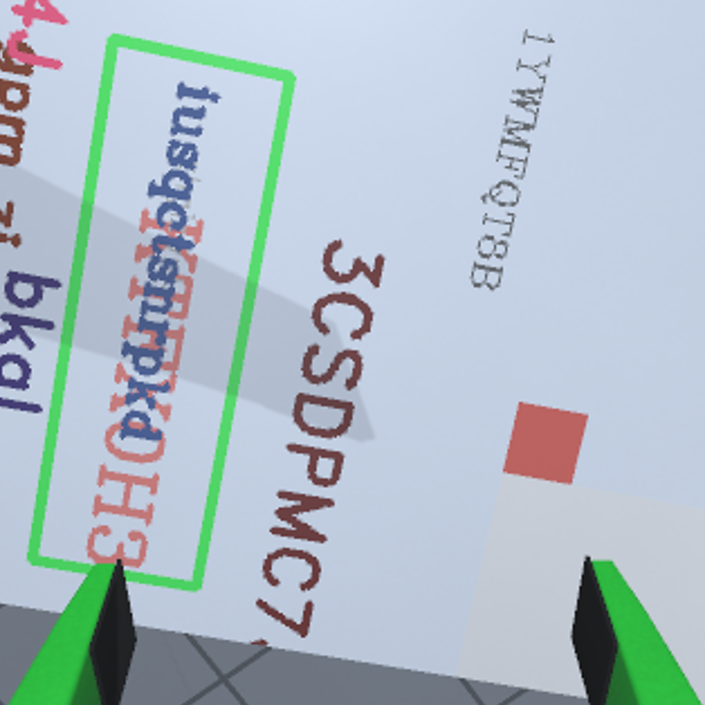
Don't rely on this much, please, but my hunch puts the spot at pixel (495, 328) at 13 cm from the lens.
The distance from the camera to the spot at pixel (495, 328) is 14 cm.
